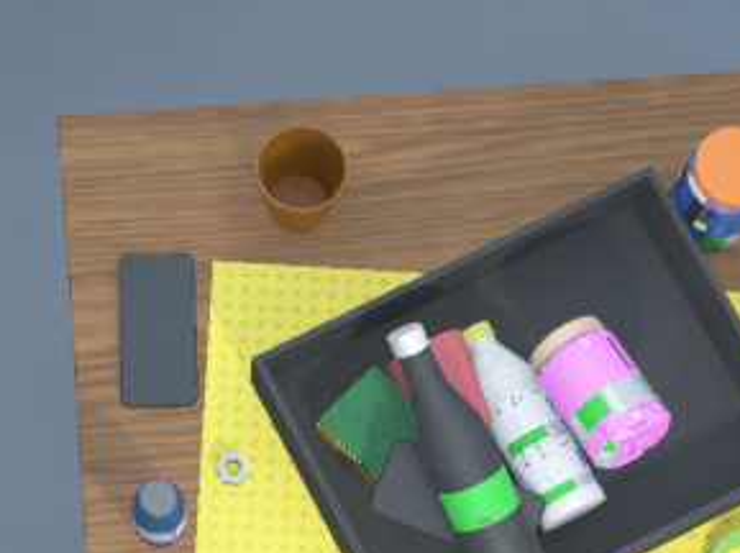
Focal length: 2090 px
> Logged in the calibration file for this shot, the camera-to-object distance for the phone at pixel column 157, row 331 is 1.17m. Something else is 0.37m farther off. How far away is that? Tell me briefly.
Going by the figure you gave, it's 1.54m.
